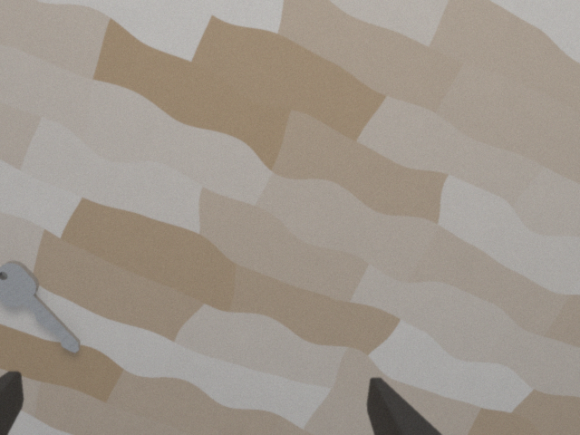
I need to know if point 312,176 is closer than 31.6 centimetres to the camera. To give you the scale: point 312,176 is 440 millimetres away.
no
